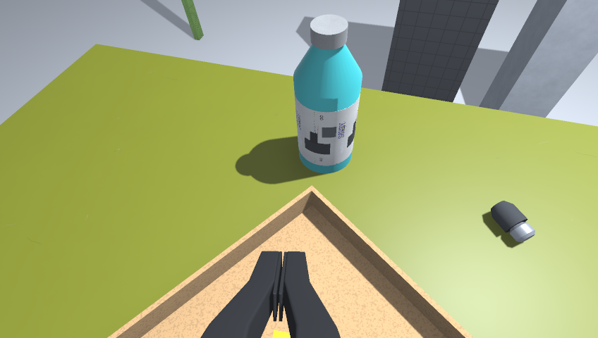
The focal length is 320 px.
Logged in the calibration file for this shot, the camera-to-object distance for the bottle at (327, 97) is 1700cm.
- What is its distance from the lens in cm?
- About 27cm, going by the photo. Is 1700cm a typo?
